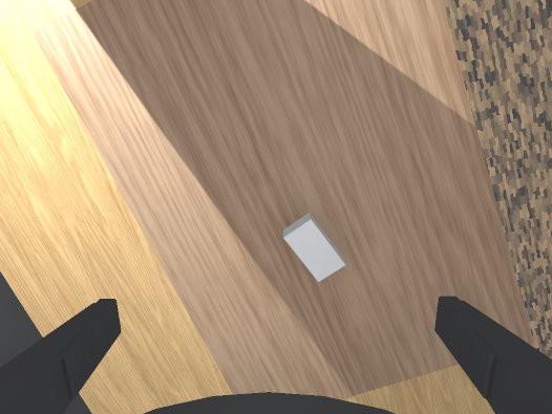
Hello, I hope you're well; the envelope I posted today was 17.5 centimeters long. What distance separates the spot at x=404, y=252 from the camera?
about 41.9 centimeters
